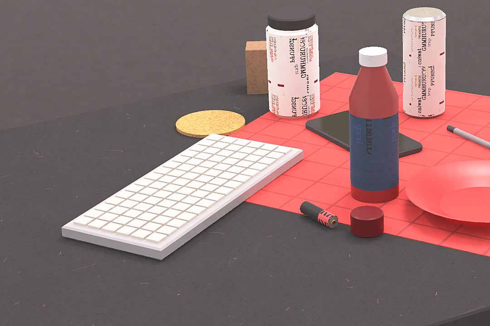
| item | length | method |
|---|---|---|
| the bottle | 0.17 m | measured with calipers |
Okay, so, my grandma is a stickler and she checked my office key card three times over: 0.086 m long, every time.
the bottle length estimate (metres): 0.17
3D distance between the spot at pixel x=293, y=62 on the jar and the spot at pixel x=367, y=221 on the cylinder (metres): 0.36
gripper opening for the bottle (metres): 0.05
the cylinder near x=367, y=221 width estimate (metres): 0.03
